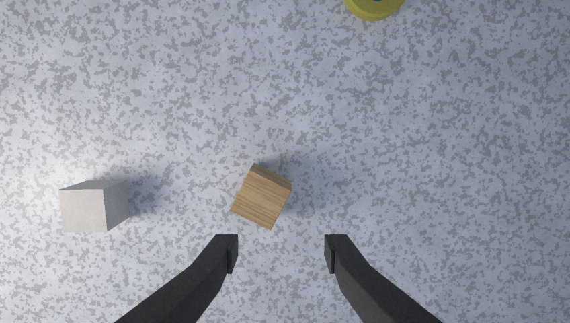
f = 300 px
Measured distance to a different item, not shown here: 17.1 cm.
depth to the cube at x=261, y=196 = 39.2 cm
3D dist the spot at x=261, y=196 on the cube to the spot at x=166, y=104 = 19.6 cm
